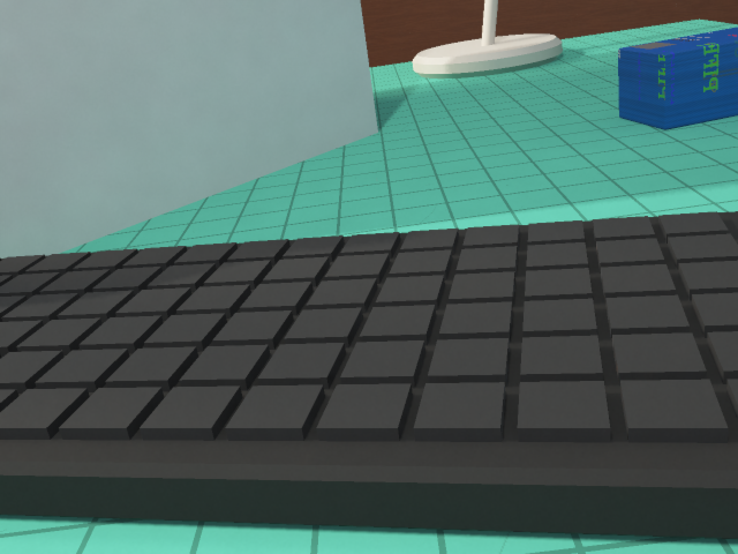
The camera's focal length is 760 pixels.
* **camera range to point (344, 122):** 0.46 metres
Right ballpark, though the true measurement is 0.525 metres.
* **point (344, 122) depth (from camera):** 0.525 metres
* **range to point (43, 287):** 0.283 metres
